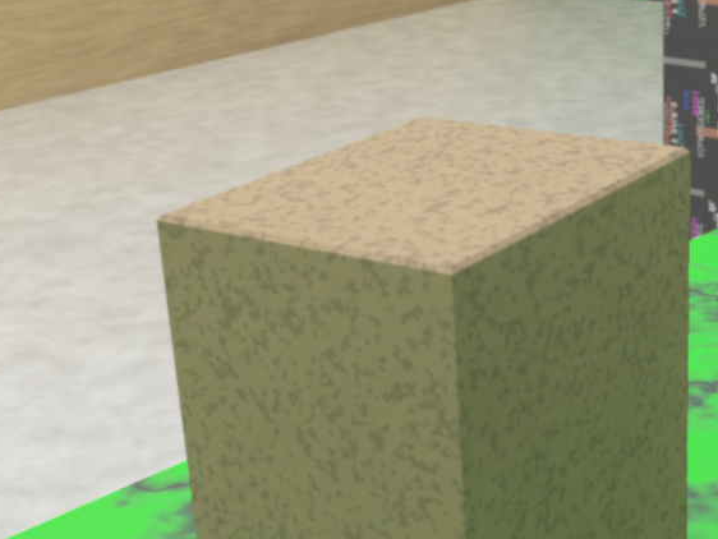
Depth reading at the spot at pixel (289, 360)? 22.8cm
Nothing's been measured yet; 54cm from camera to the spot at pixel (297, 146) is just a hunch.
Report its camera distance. 323.6cm
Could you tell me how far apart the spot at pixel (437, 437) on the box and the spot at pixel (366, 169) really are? 5.7cm
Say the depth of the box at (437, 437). 21.5cm
